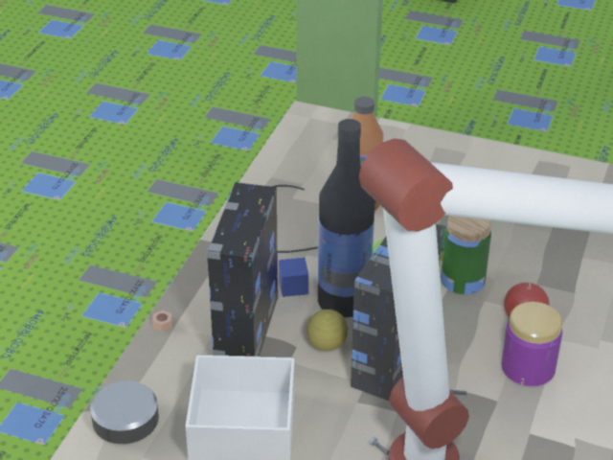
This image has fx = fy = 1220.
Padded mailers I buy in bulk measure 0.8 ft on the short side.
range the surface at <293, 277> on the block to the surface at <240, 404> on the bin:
0.8 ft
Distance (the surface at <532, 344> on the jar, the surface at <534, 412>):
0.3 ft
